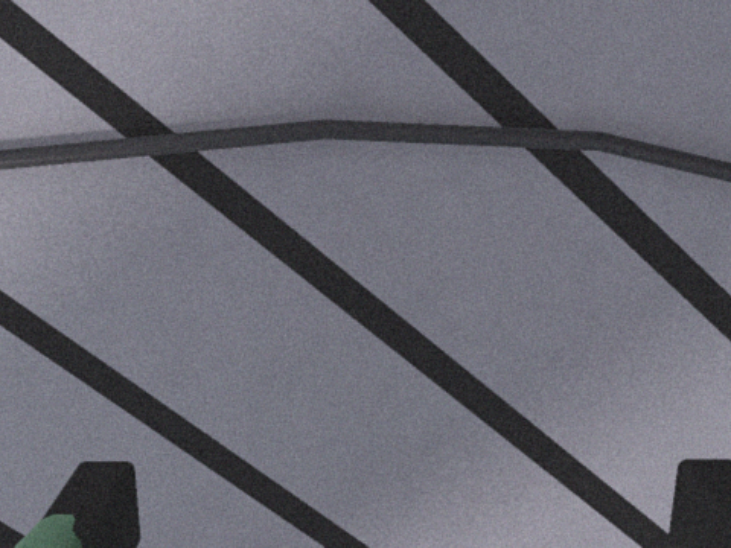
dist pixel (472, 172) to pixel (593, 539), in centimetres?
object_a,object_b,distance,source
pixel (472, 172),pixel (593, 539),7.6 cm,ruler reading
7.6 cm

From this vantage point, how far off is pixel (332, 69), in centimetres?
roughly 10.7 cm

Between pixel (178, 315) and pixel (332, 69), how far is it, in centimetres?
roughly 4.7 cm

